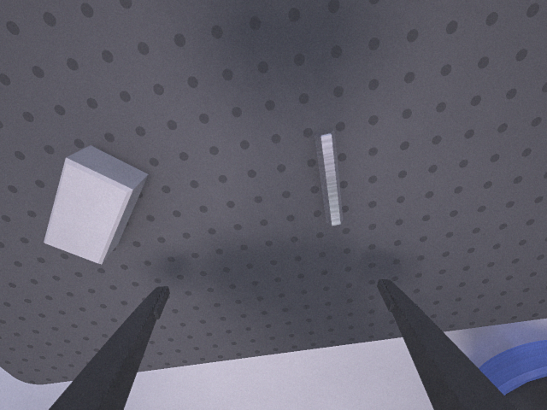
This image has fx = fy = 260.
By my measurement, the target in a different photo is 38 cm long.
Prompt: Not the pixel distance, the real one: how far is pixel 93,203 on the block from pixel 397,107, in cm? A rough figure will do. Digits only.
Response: 14

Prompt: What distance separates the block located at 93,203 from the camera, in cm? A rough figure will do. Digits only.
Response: 11

